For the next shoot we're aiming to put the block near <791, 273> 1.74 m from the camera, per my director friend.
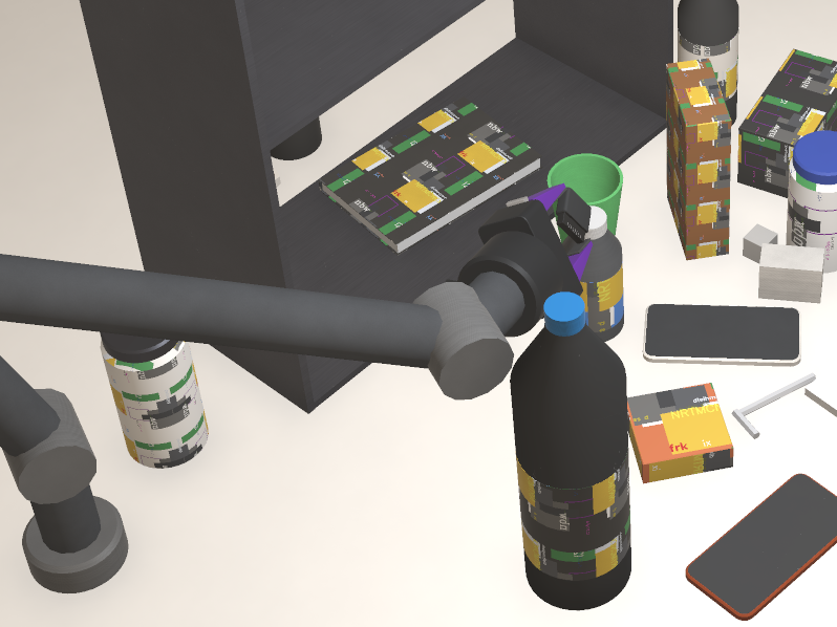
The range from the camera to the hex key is 1.93 m.
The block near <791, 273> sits 2 m from the camera.
